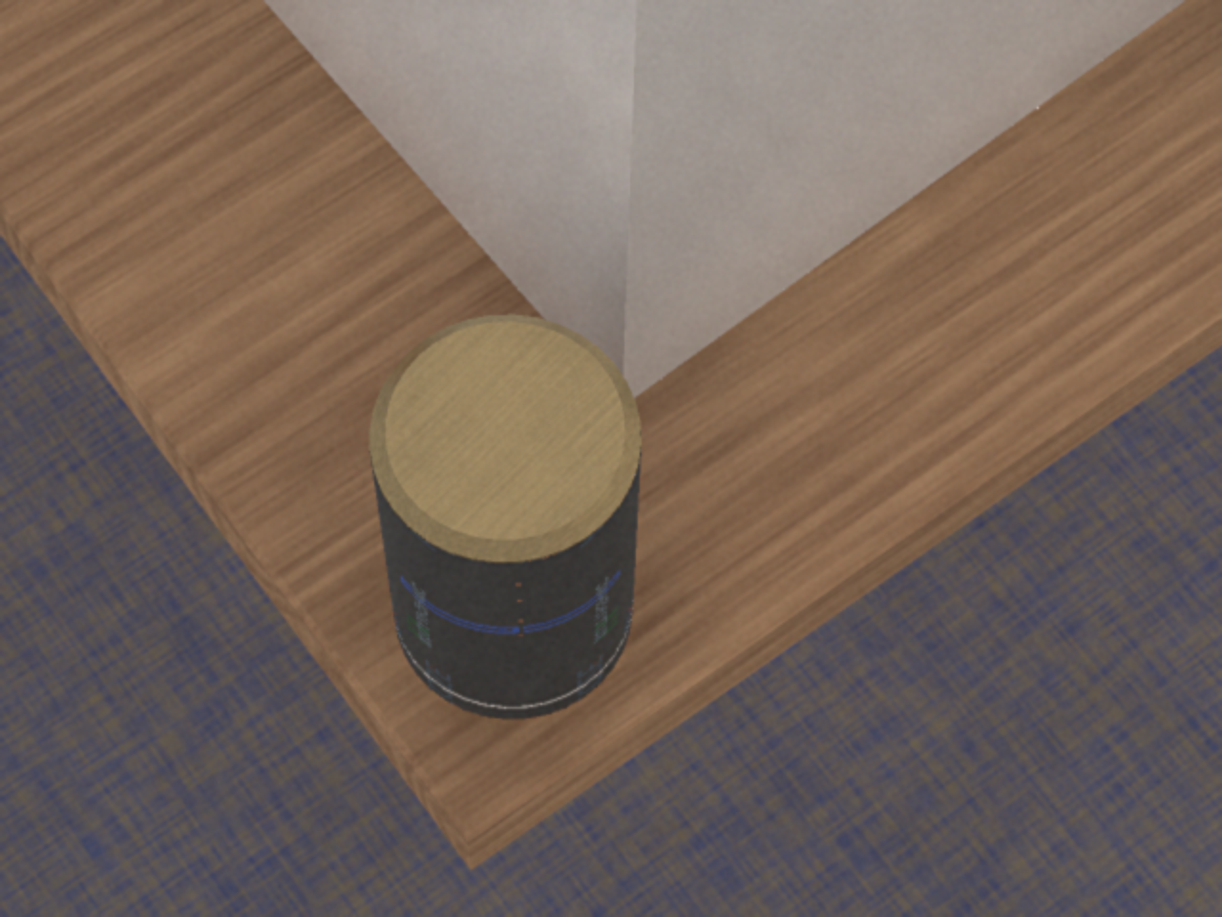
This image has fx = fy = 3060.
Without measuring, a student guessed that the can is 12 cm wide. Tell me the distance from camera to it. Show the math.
Physical size ≈ 6.3 cm
Edges: (380, 517), (636, 517)
Size in the image = 636 - 380 = 256 px
Distance from the camera = focal length · physical size / size in the image = 3060 · 6.3 / 256 = 75.3 cm
